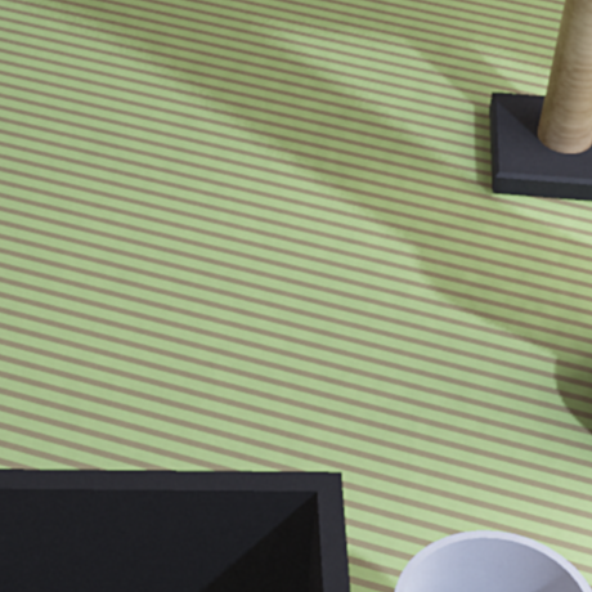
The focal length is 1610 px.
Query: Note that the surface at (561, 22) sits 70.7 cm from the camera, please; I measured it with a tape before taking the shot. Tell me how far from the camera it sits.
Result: 70.7 cm
